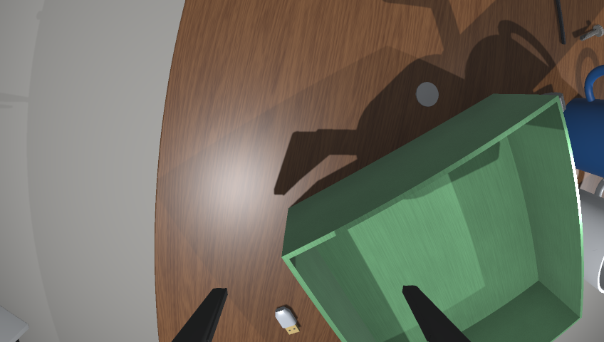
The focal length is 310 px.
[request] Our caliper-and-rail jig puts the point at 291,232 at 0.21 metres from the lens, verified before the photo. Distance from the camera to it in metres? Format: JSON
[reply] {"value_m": 0.21}
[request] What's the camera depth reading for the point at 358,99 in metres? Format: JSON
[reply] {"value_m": 0.25}
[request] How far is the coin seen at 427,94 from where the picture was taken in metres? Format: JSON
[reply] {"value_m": 0.24}
